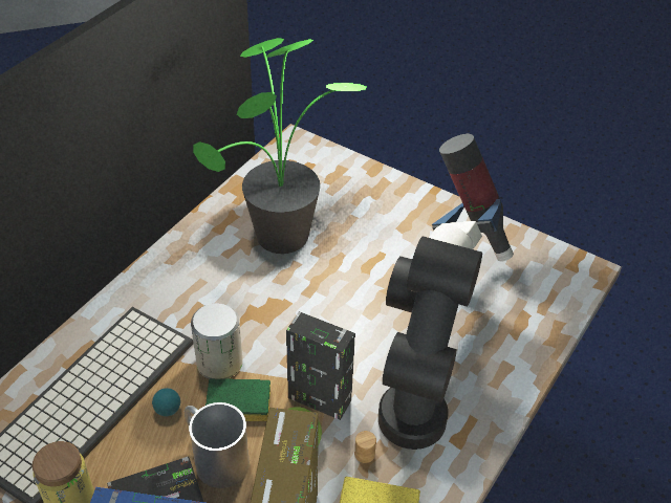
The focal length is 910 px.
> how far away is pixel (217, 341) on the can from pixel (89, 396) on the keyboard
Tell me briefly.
It comes to 22.3 cm.
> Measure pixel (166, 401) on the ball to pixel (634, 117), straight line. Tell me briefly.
They're about 232 cm apart.
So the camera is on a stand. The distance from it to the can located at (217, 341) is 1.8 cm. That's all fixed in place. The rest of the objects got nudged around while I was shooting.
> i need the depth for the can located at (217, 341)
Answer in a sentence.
I think there's been a mix-up: it looks like 136.4 cm, not 1.8 cm.
